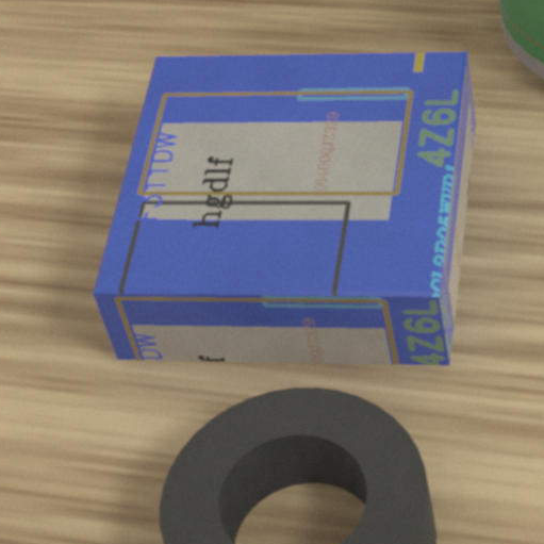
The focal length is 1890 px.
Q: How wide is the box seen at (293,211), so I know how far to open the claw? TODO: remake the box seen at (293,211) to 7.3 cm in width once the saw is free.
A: 8.4 cm.
